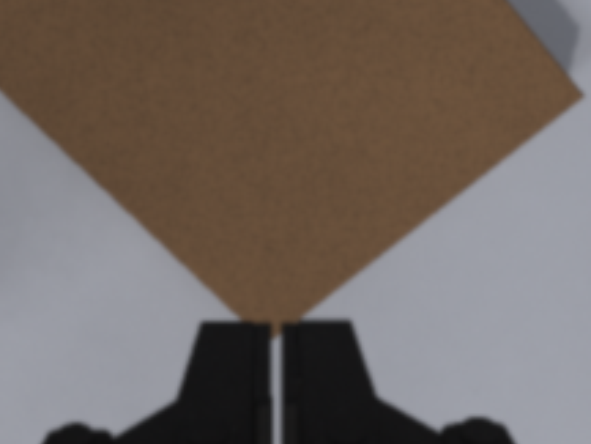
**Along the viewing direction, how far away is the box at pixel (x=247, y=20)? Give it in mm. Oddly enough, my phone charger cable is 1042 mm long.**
The range from the camera to the box at pixel (x=247, y=20) is 335 mm.

